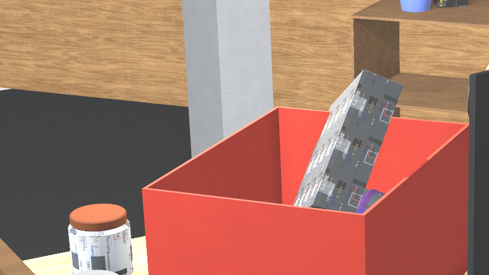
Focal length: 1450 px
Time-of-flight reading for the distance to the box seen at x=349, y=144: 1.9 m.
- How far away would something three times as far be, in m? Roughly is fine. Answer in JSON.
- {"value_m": 5.7}
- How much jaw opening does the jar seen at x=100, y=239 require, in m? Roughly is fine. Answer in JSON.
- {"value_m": 0.1}
